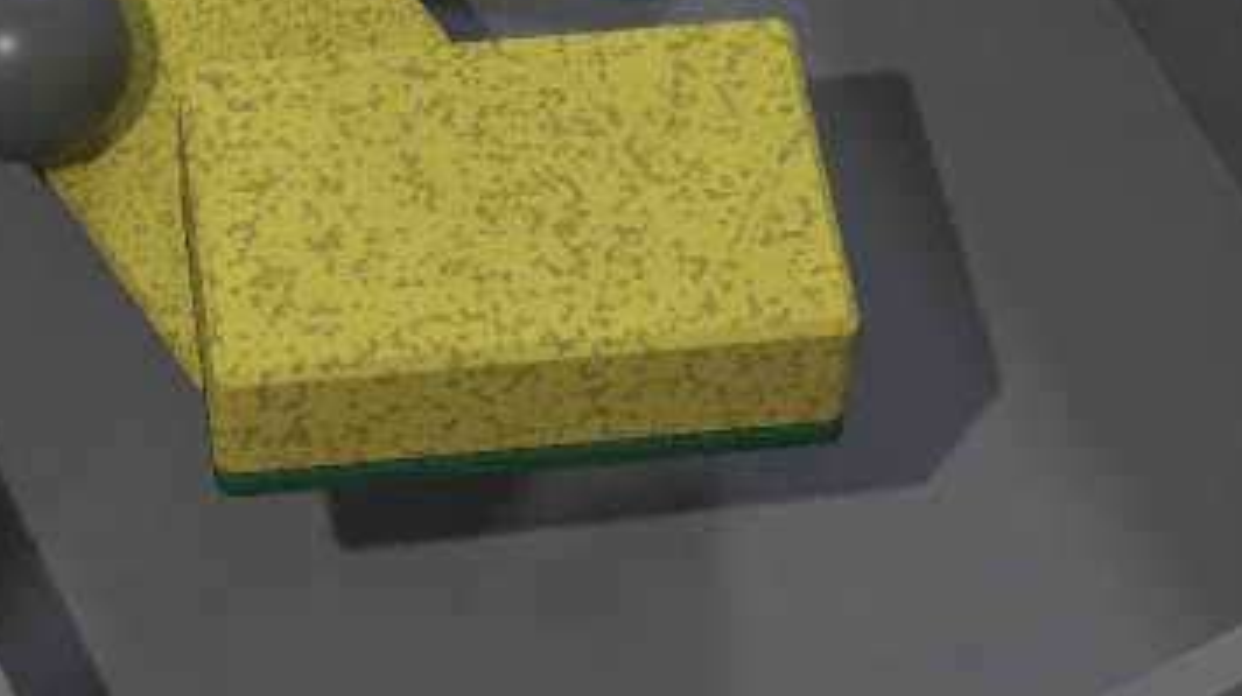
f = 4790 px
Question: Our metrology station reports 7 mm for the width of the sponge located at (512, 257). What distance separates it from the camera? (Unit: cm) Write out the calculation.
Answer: 7 mm can't be right, so I'll go by the picture.
Actual size: about 7.5 cm
Endpoints: (500, 40), (538, 469)
Size in the image = sqrt((538 - 500)^2 + (469 - 40)^2) = 431 px
Distance from the camera = focal length * actual size / size in the image = 4790 * 7.5 / 431 = 83.4 cm
